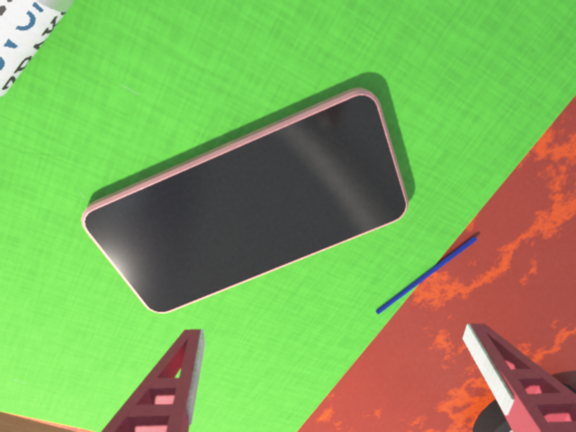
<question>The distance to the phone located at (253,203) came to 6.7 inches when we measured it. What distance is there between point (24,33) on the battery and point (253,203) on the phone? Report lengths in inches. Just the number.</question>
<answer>3.6</answer>
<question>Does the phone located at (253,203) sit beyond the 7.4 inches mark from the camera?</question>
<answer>No</answer>
